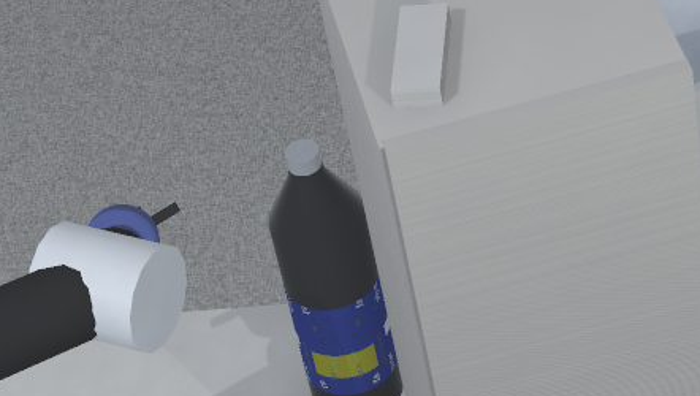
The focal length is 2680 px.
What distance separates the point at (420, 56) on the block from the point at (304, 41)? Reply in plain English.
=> The Euclidean distance from the point at (420, 56) on the block to the point at (304, 41) measures 2.11 metres.
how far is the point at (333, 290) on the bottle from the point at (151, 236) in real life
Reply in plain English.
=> The segment joining the point at (333, 290) on the bottle and the point at (151, 236) has a length of 0.18 metres.
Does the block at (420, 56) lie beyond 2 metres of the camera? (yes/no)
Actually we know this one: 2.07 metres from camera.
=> yes
